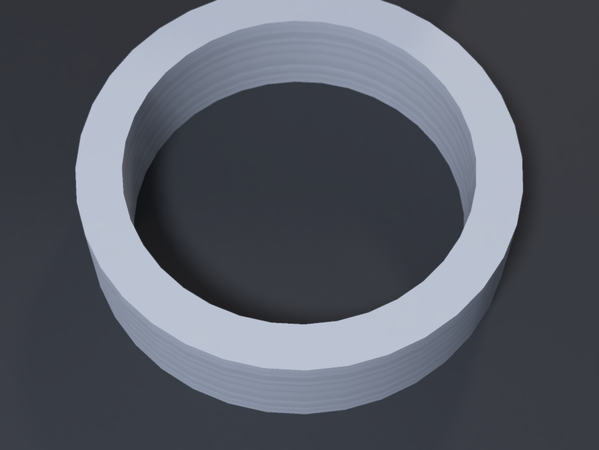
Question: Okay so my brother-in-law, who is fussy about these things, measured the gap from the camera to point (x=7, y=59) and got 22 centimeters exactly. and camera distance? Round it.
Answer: 22 centimeters

